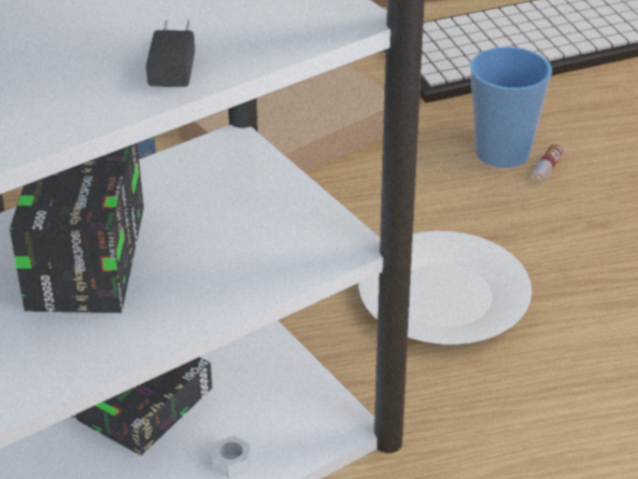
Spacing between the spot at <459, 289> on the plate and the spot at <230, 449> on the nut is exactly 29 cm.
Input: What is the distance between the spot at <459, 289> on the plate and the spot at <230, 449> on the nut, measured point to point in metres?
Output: 0.29 m
